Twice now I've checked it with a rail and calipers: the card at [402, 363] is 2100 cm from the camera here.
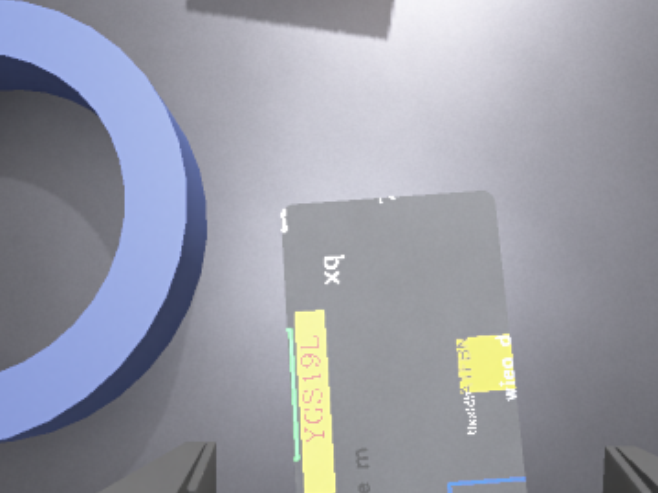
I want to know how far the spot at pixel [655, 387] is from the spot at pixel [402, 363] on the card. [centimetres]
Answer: 6.1 cm.
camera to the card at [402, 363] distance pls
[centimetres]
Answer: That 2100 cm doesn't fit this picture. I'd estimate 19.7 cm.
